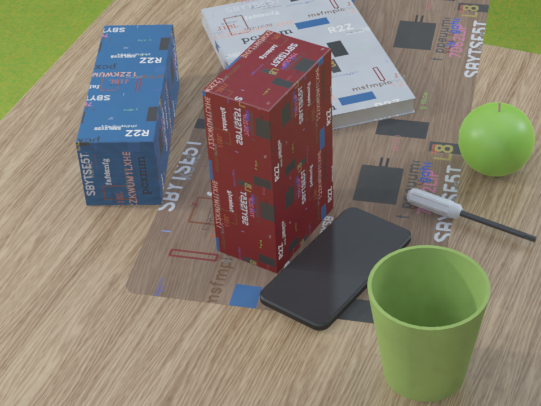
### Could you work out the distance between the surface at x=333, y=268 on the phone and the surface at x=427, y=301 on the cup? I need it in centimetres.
around 11.2 cm

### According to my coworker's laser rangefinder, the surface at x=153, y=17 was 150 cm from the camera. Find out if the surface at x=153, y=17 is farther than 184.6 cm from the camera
no

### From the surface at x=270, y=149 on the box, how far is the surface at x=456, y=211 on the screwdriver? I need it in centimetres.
around 22 cm

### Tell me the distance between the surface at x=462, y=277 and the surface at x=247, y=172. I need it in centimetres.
around 20.3 cm

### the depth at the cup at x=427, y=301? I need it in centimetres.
around 106.3 cm

